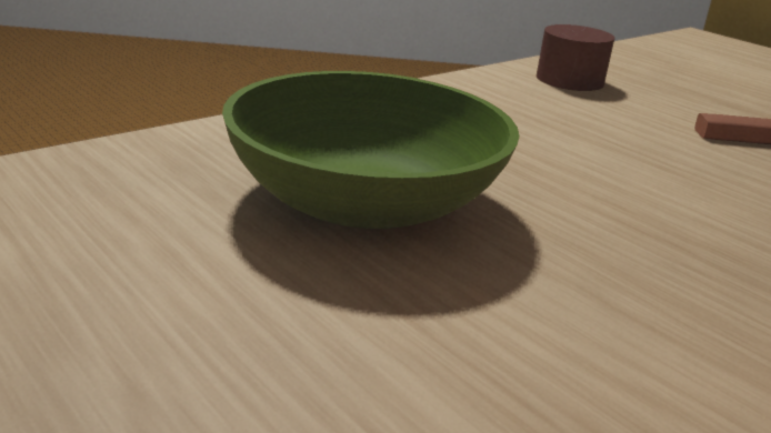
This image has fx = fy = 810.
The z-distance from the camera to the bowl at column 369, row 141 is 29.9 cm.
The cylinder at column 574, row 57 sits 39.2 cm from the camera.
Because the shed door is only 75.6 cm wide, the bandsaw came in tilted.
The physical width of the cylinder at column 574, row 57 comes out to 3.3 cm.
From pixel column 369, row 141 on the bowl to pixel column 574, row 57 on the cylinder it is 14.8 cm.
